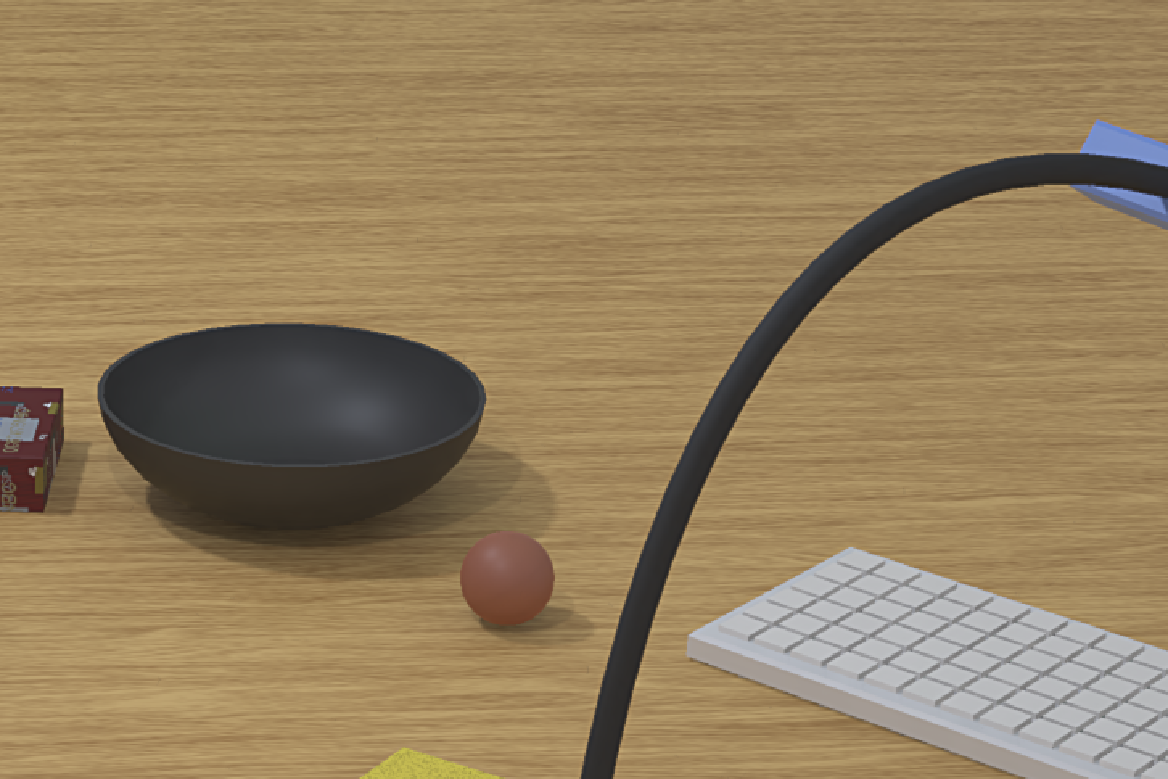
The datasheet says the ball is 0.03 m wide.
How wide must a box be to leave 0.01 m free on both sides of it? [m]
0.05 m
